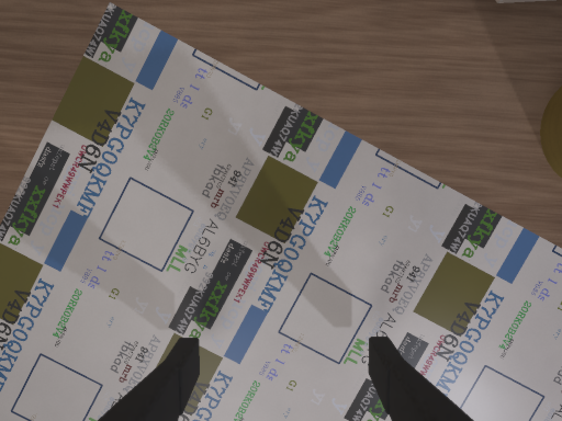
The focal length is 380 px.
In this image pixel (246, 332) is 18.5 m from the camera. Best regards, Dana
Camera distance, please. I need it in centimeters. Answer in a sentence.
Roughly 18.5 cm. The 18.5 m figure must have the wrong number or unit.
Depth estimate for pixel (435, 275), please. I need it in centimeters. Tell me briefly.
Maybe 18.3 cm.
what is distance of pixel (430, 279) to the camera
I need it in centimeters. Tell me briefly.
Somewhere near 18.4 cm.
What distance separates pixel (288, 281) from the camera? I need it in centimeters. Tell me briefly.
Looks like 18.3 cm.
